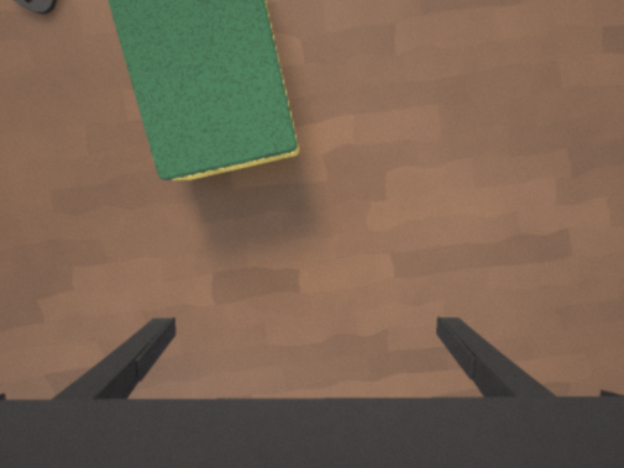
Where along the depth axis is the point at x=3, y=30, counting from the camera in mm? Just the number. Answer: 199
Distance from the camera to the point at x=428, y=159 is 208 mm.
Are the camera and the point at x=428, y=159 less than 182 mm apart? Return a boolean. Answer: False
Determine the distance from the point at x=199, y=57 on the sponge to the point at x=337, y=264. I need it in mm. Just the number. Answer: 119
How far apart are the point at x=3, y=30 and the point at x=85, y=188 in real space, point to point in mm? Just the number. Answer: 84
